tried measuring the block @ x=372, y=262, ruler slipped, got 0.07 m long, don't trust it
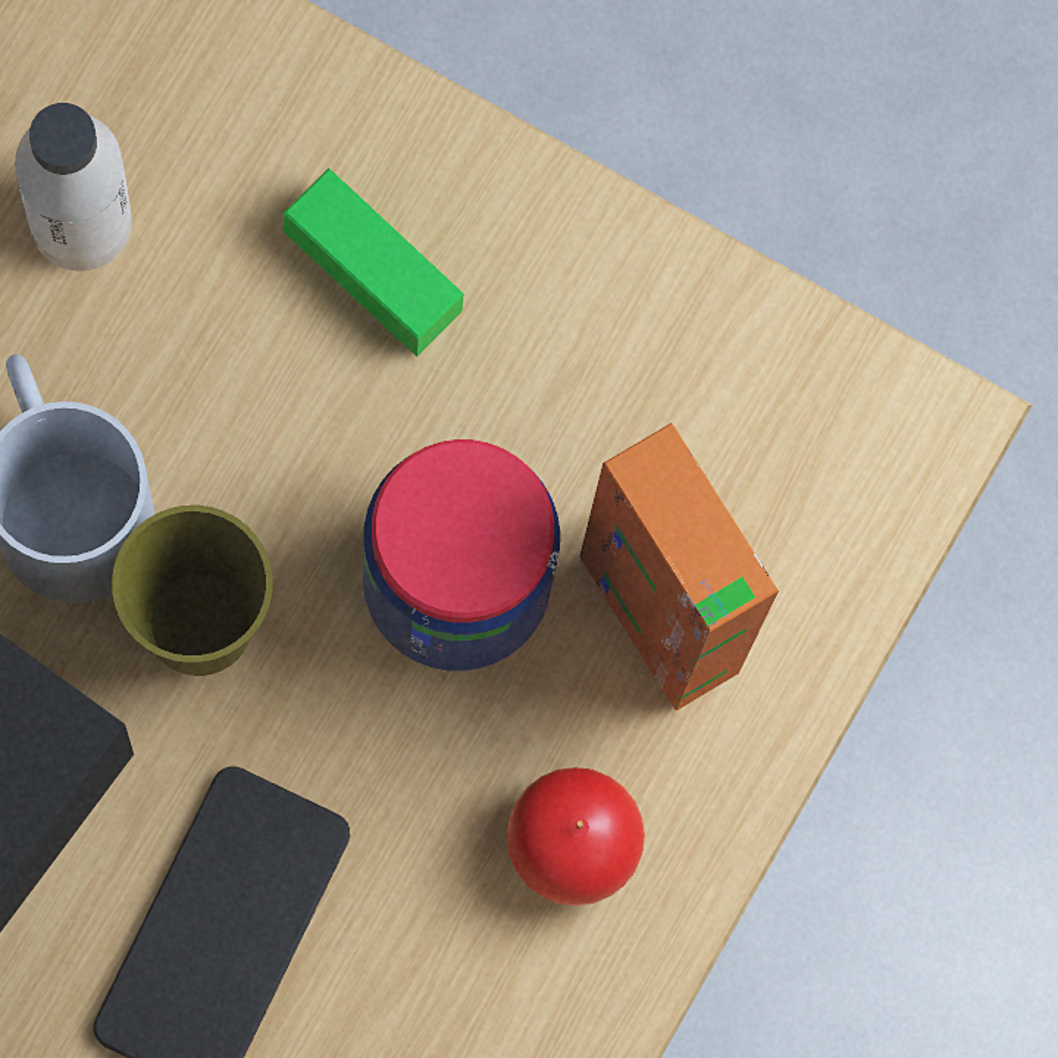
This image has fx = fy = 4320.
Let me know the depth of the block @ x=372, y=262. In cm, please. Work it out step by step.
Real size ≈ 9.2 cm
Edges: (302, 195), (443, 328)
Size in pixels = sqrt((443 - 302)^2 + (328 - 195)^2) = 194 px
Depth = focal length * real size / size in pixels = 4320 * 9.2 / 194 = 204.9 cm
